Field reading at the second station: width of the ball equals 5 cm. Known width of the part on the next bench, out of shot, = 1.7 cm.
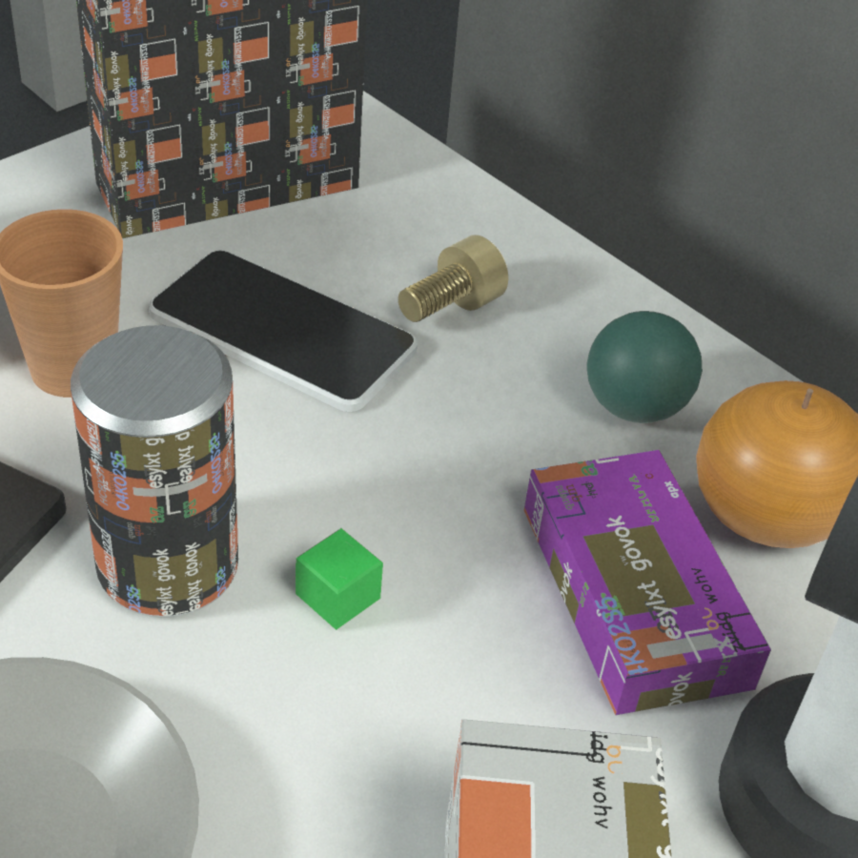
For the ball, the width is 5 cm.
